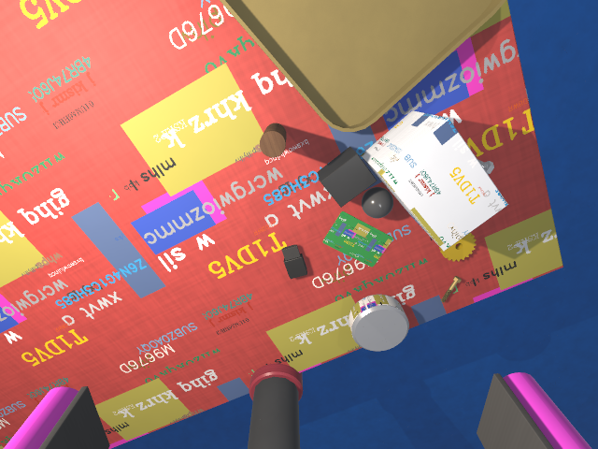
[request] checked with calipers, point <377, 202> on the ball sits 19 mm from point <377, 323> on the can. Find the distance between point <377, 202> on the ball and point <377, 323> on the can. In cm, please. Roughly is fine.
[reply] It looks closer to 19cm, so I'd double-check that 19 mm.
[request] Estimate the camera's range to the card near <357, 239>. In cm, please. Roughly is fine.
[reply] 46cm
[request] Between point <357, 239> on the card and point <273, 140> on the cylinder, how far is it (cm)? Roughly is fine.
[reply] 20cm
